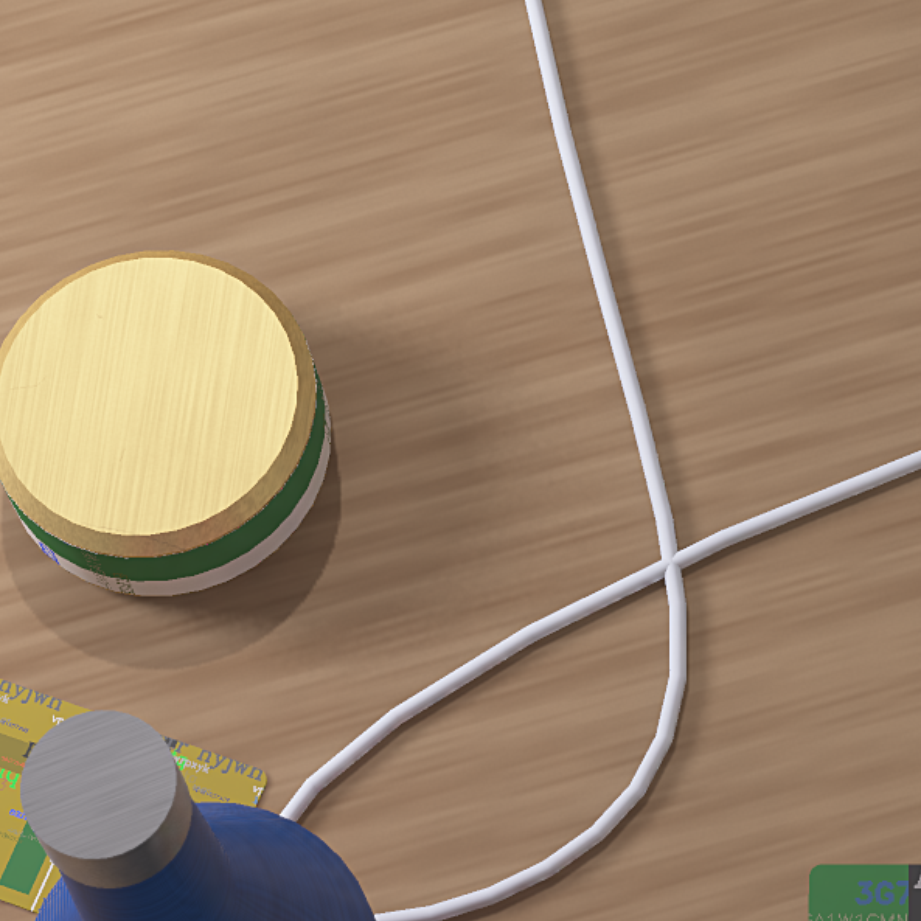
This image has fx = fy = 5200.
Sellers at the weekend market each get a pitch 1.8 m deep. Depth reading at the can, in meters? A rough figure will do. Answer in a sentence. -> It's roughly 1.3 m from the lens.
